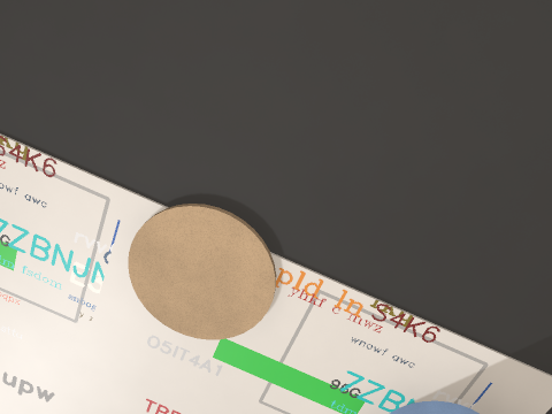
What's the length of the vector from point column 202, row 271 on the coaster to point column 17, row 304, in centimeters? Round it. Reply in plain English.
I get 14 cm.
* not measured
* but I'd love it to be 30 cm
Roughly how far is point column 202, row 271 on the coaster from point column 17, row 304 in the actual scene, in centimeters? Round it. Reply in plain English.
Somewhere around 14 cm.
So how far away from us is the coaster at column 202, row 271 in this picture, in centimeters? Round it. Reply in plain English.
Roughly 27 cm from the viewpoint.
